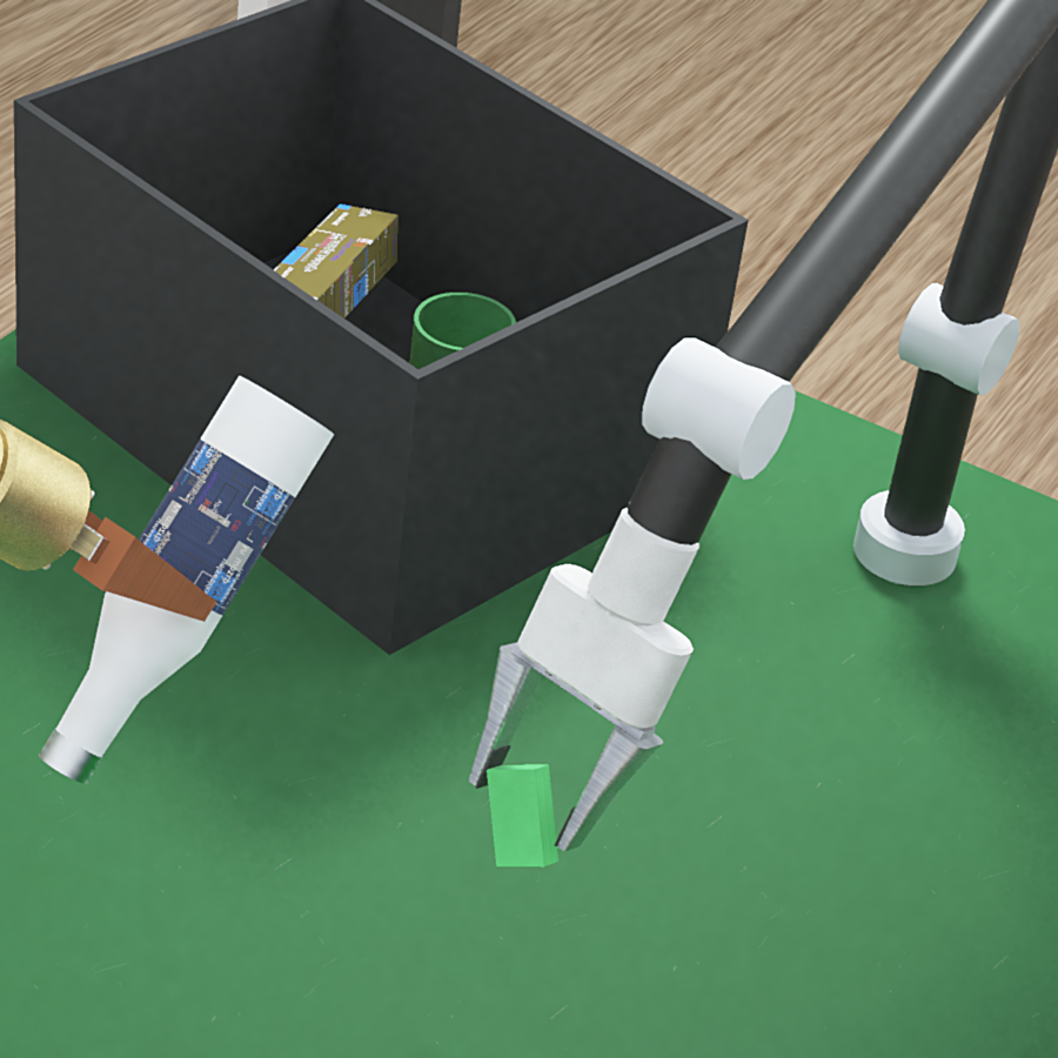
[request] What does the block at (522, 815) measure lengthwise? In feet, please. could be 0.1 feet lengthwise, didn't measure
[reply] 0.2 feet
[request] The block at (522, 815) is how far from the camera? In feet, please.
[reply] 4.9 feet
